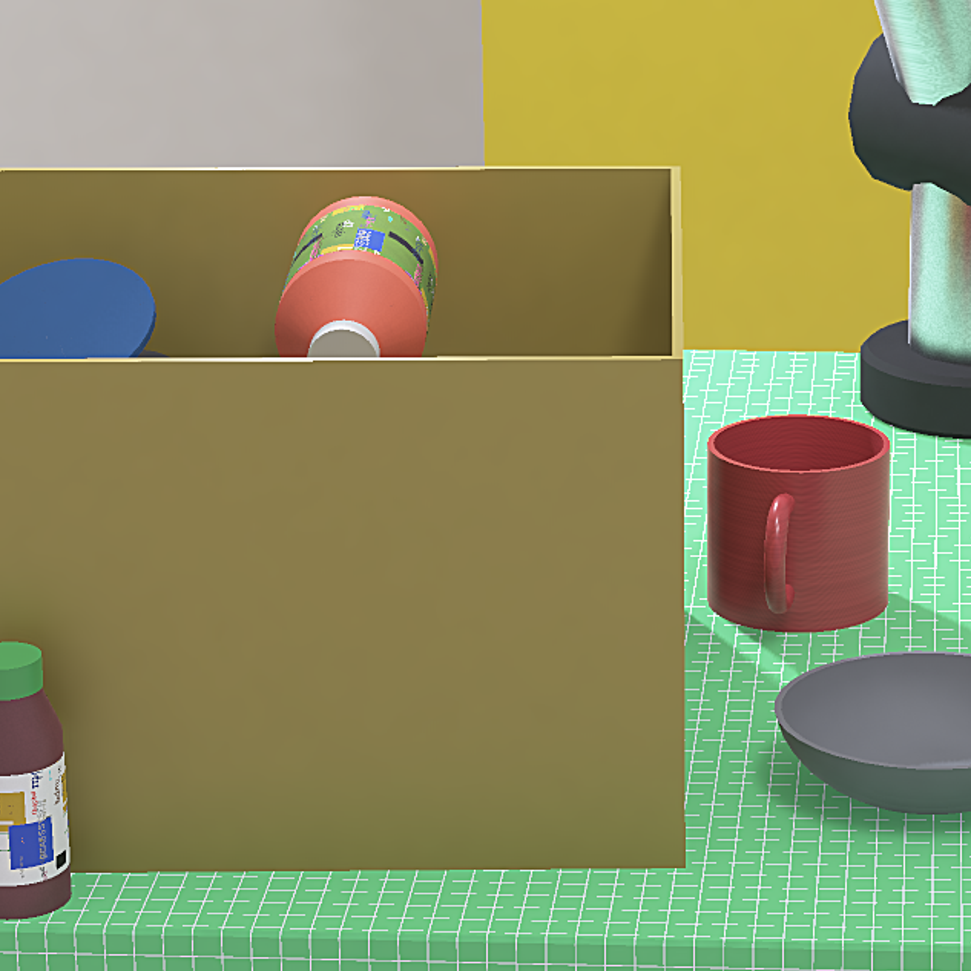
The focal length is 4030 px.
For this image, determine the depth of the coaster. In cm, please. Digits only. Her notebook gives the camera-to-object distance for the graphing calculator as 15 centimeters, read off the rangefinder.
181
